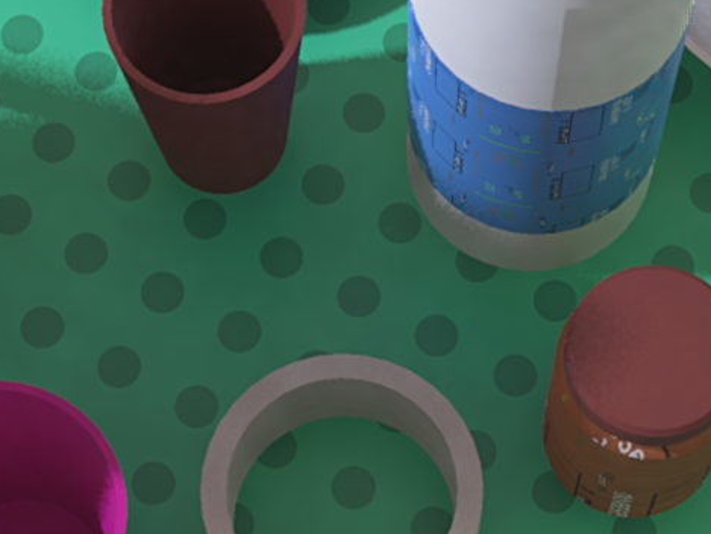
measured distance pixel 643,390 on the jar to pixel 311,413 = 14.3 cm
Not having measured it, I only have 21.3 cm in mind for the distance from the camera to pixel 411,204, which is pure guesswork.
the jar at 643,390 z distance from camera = 90.4 cm
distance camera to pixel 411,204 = 103.6 cm
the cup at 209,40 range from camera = 102.1 cm
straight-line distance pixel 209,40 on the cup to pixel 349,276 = 9.6 cm
